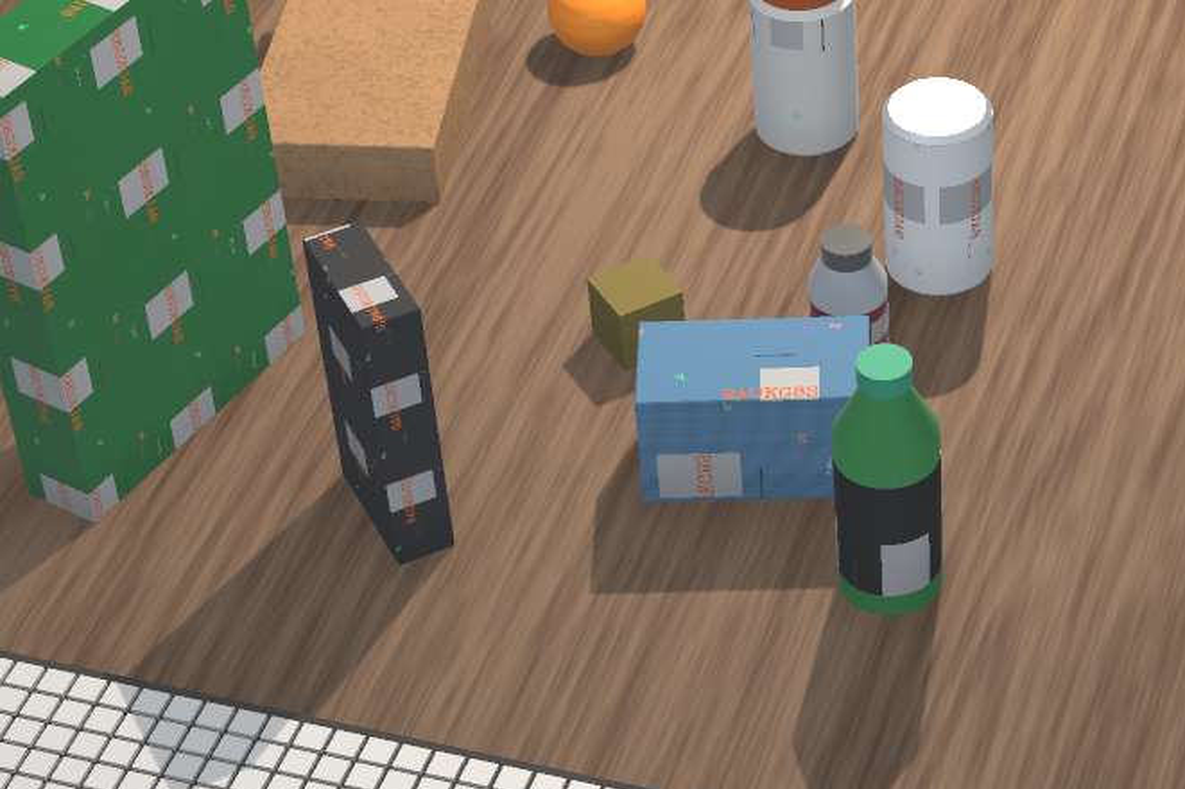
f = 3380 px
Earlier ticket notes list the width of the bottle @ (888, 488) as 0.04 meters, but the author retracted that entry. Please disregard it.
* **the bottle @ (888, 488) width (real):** 0.06 meters
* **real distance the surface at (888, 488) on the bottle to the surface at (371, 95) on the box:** 0.55 meters
